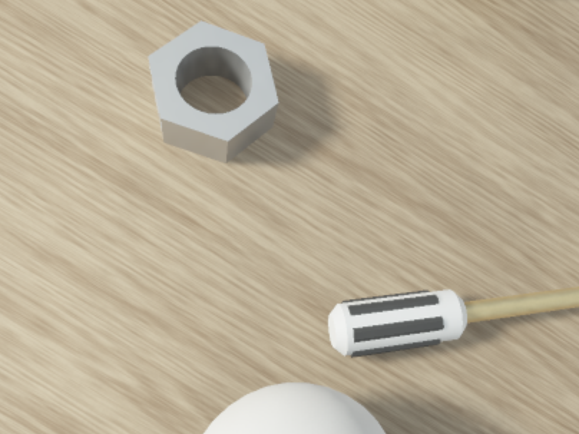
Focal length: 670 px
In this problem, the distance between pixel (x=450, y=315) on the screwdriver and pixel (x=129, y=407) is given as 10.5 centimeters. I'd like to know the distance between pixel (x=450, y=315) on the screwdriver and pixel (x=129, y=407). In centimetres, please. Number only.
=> 10.5
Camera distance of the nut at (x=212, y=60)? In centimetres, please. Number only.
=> 23.9
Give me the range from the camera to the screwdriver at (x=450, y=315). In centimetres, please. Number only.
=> 21.5
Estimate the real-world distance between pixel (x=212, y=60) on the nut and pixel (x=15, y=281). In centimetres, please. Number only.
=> 9.7
